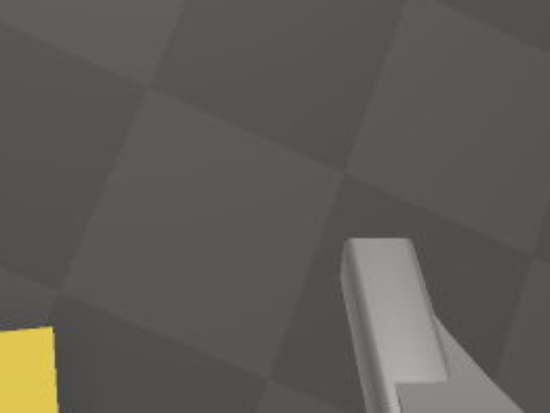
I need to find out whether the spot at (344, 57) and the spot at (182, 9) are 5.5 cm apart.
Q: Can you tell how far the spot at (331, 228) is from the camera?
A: 24.3 cm
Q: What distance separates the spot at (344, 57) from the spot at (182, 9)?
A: 4.6 cm
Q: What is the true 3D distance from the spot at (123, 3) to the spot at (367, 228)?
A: 8.7 cm
